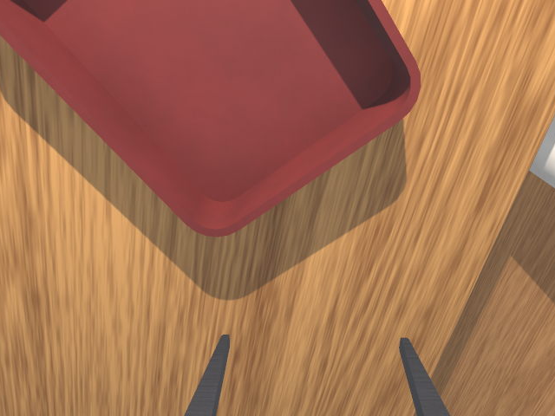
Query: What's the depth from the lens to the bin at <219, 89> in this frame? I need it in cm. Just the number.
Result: 32.9
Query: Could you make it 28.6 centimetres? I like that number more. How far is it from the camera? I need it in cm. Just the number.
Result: 32.9
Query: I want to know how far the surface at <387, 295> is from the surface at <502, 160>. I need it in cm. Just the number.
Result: 16.4
